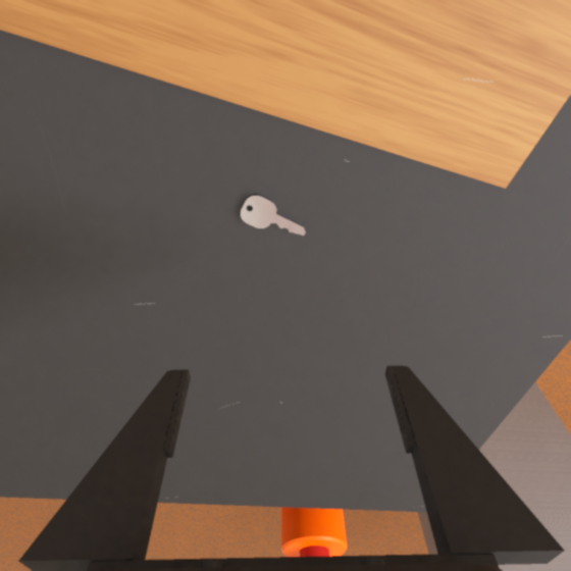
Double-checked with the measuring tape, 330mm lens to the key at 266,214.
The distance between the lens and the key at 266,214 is 330mm.
